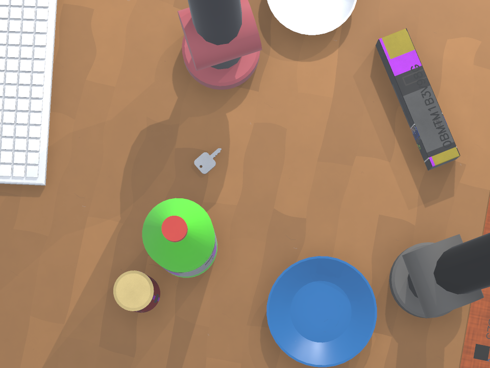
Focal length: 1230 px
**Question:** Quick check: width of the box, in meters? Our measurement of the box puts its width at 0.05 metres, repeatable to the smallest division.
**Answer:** 0.05 metres

